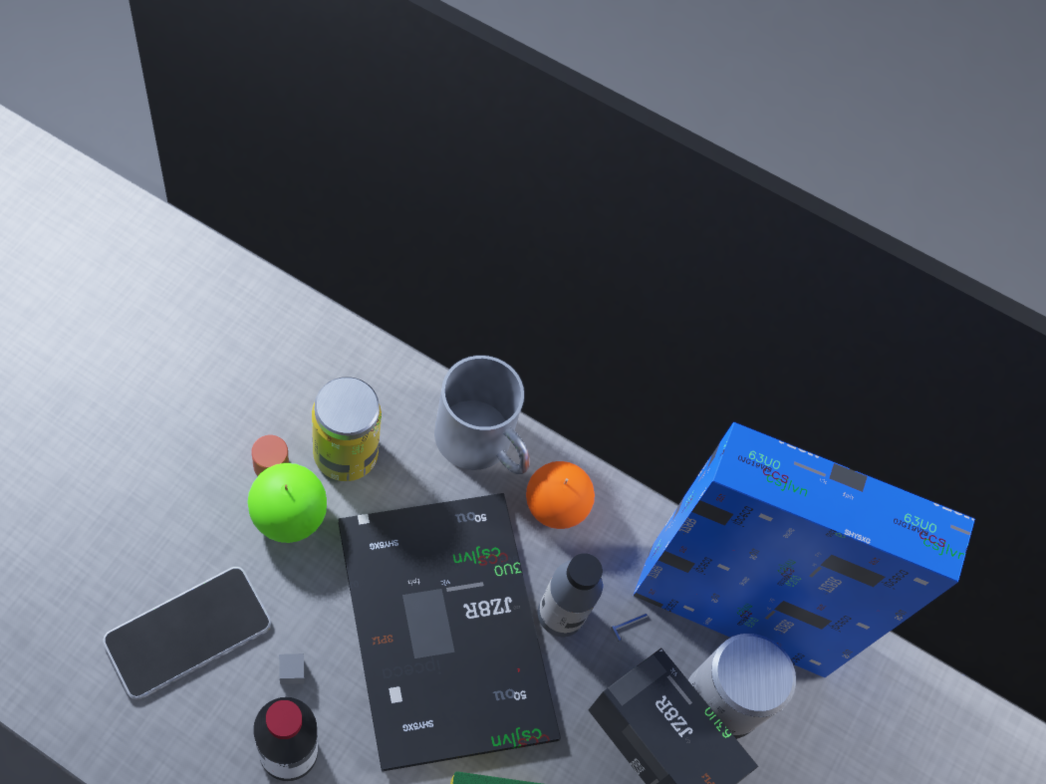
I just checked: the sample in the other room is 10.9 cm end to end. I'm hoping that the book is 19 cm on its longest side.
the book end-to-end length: 24.5 cm
